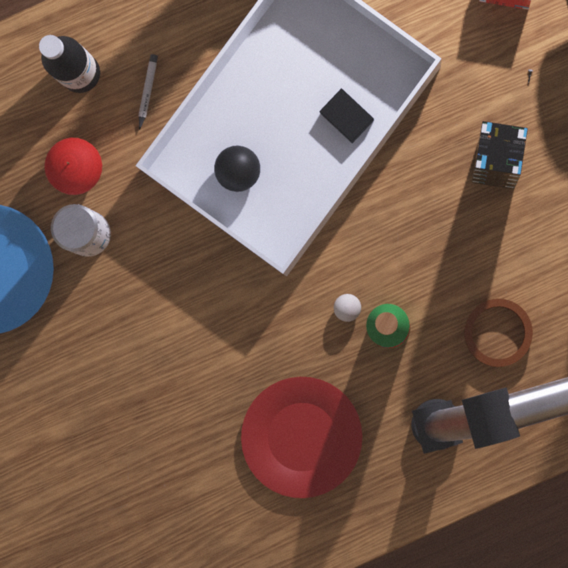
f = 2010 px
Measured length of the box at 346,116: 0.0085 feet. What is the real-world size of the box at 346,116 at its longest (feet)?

It looks closer to 0.2 feet, so I'd double-check that 0.0085 feet.

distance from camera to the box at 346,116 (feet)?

9.5 feet

